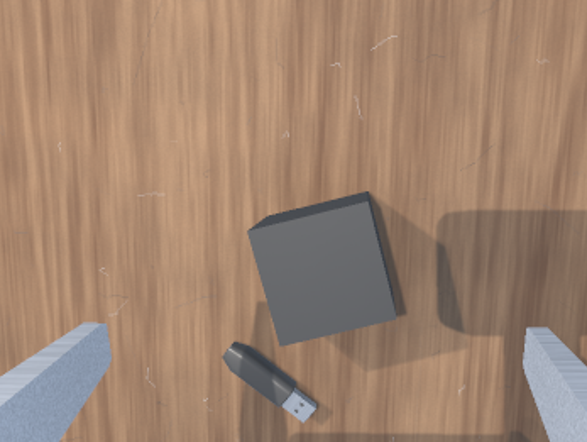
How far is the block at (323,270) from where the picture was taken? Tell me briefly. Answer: I'd say 0.206 m.
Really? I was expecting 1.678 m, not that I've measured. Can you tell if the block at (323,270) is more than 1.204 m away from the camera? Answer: no
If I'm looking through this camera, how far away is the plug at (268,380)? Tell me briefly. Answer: 0.245 m, roughly.
